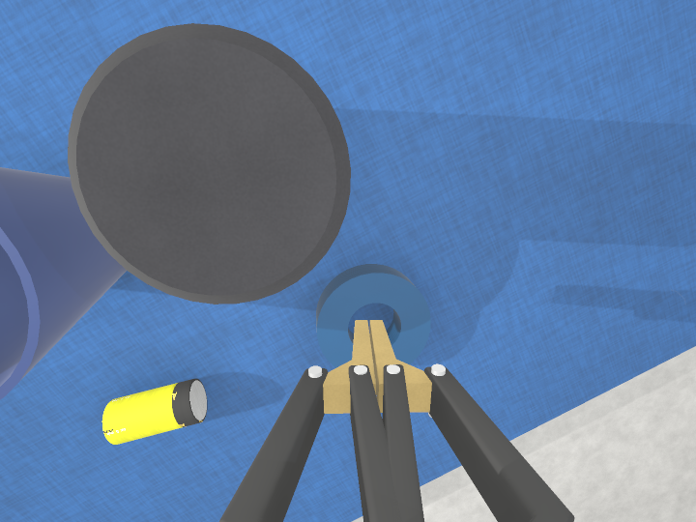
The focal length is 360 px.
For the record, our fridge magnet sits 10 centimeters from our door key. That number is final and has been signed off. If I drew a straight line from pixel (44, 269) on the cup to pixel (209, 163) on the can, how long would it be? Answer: about 7.4 centimeters
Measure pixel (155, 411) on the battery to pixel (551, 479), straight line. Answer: about 143.6 centimeters
